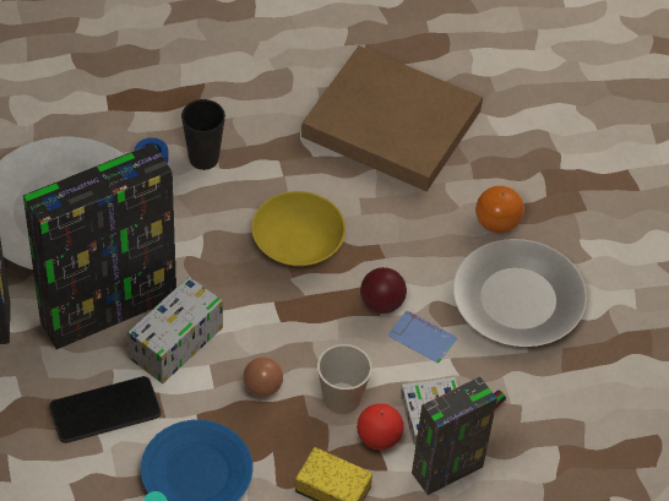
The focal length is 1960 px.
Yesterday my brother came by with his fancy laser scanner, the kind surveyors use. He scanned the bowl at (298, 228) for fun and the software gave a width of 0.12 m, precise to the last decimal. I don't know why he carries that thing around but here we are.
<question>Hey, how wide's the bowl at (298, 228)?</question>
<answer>The span of the bowl at (298, 228) from edge to edge is 0.12 m.</answer>
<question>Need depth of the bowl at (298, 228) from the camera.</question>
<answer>The range from the camera to the bowl at (298, 228) is 2.55 m.</answer>
